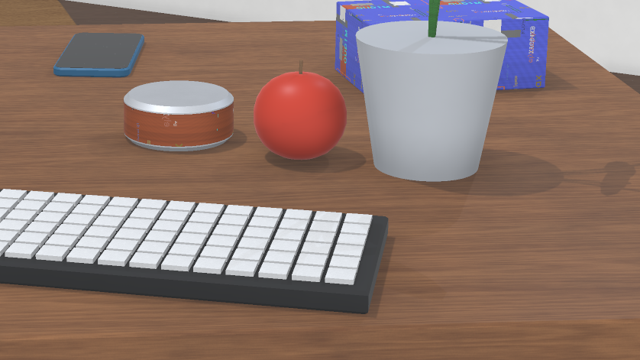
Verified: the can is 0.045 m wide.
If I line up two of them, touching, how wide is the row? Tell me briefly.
That would be 0.09 m.
